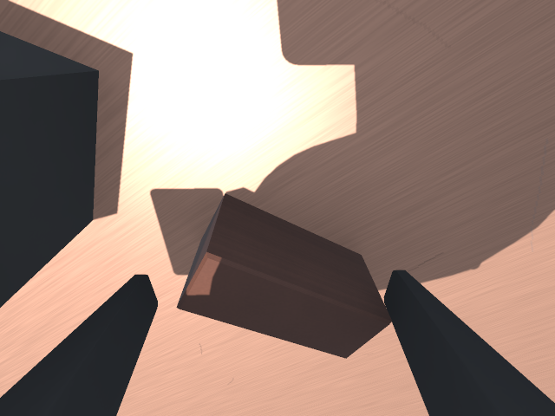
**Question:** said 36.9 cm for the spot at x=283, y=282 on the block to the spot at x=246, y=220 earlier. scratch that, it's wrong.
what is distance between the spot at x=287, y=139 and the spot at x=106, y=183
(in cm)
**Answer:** Somewhere around 6.8 cm.

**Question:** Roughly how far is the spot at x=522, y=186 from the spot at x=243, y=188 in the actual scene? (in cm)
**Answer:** That's roughly 10.9 cm.

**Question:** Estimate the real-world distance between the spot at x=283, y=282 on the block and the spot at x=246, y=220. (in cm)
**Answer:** I get 2.6 cm.

